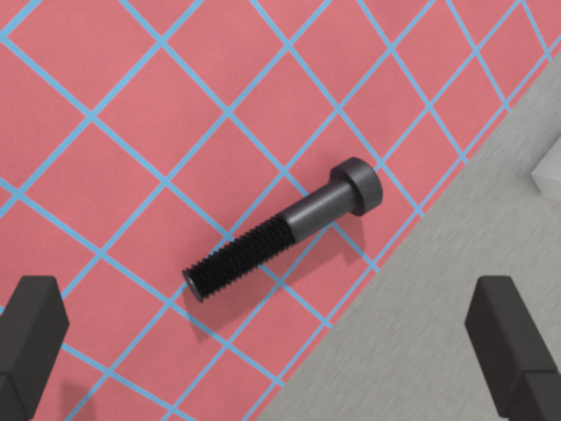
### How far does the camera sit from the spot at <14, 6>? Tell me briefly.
Depth: 132 millimeters.

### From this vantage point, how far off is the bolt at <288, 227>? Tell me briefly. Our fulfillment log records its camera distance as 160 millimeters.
It's 160 millimeters, as stated.

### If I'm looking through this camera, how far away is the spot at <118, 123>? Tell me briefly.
142 millimeters from the camera.

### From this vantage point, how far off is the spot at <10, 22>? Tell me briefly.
The depth is 125 millimeters.

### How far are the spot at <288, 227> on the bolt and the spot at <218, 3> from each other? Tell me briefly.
I get 64 millimeters.

